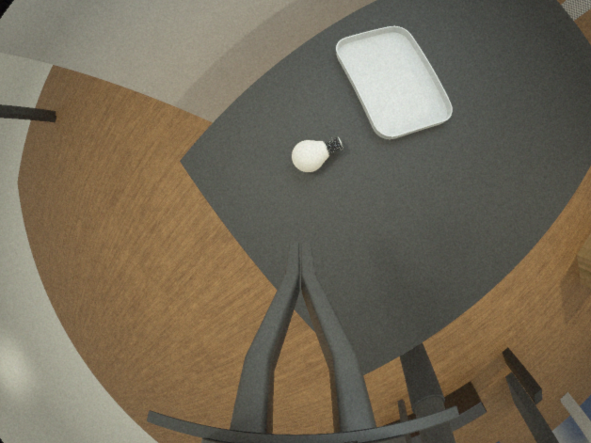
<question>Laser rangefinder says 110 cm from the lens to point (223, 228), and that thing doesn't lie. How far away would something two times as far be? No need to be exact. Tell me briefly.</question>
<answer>It works out to 220 cm.</answer>
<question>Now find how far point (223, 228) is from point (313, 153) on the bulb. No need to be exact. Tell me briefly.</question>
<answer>The distance from point (313, 153) on the bulb to point (223, 228) is 87 cm.</answer>
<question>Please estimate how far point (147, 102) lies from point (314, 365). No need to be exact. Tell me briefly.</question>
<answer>Going straight from point (147, 102) to point (314, 365) covers 187 cm.</answer>
